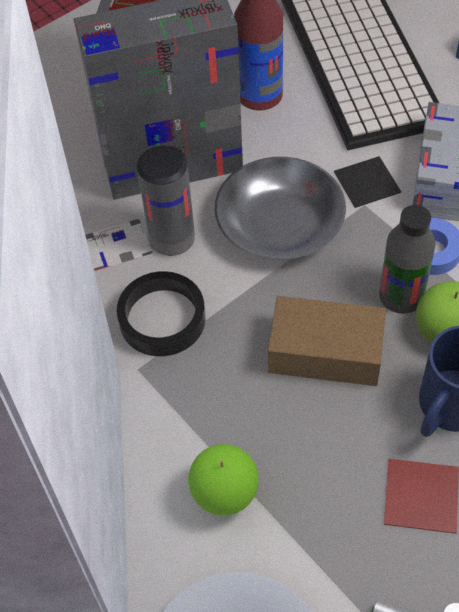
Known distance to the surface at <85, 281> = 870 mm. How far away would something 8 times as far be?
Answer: 6960 mm.
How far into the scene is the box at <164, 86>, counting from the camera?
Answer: 1103 mm.
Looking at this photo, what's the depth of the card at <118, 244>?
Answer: 1195 mm.
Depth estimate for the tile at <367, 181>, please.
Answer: 1231 mm.
